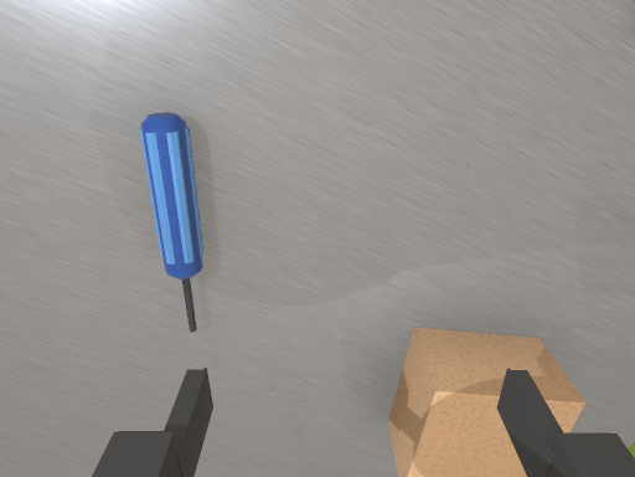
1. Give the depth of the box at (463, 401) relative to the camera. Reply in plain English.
It's about 19.2 centimeters away.
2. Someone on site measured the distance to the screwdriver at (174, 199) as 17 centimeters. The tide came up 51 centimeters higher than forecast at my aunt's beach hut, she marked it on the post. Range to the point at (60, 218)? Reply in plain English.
That's 19.1 centimeters.
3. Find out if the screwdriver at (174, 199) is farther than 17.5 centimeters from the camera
No
